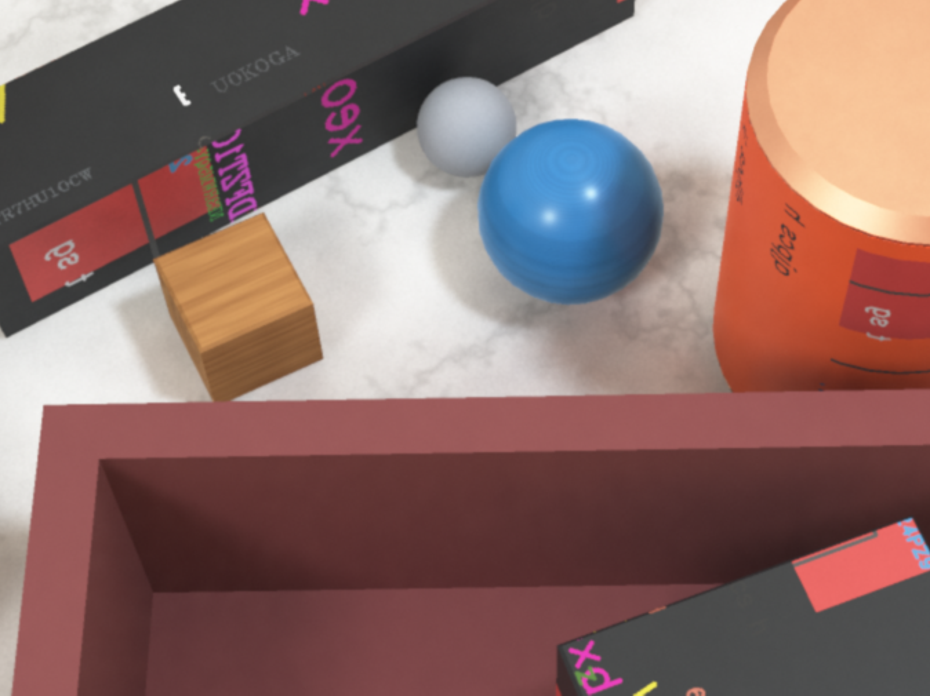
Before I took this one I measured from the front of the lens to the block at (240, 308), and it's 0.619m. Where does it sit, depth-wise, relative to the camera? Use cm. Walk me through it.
Depth ≈ 61.9 cm (your figure)
So the depth is 61.9 cm.
